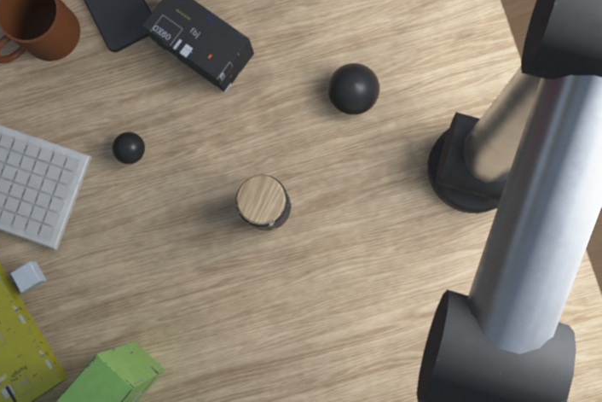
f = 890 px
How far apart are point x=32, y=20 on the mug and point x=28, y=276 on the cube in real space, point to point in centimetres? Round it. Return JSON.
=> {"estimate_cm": 35}
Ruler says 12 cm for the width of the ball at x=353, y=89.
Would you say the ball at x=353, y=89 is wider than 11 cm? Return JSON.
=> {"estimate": true}
